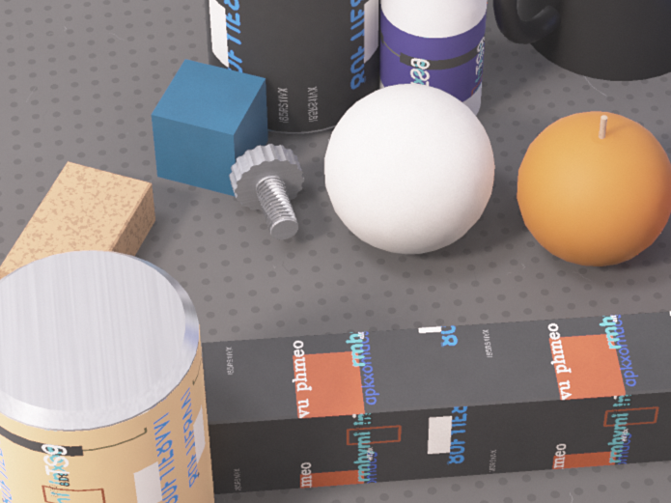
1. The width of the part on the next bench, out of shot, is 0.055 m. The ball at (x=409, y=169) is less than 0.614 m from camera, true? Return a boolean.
false
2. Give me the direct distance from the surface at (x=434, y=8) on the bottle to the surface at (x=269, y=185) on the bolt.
0.097 m
